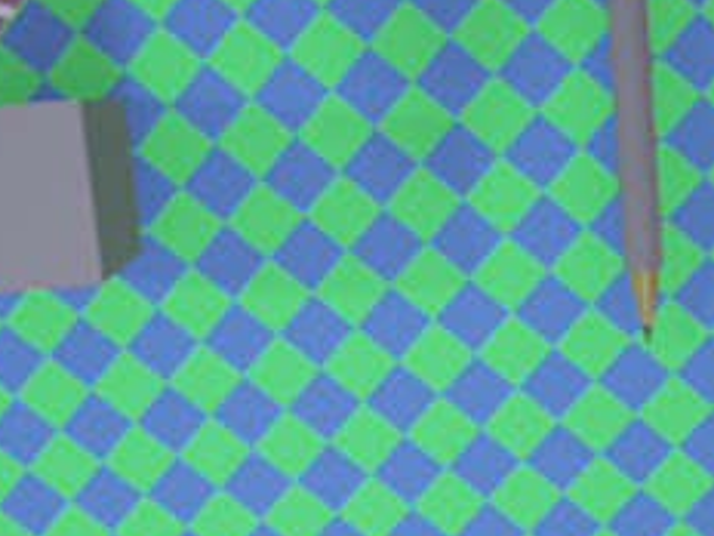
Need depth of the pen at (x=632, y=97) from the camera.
20.9 cm from the camera.
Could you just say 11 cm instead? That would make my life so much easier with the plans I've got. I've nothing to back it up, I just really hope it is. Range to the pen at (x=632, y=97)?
I'd estimate 20.9 cm.
